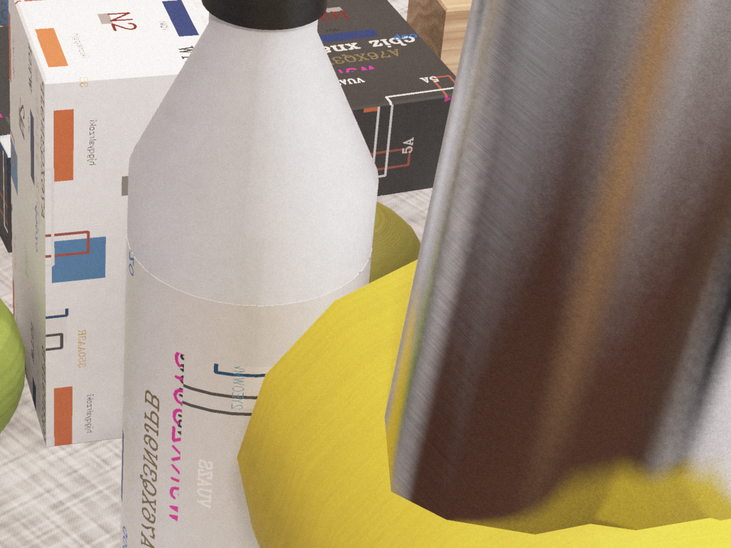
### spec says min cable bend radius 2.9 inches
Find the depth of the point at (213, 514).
~21.5 inches

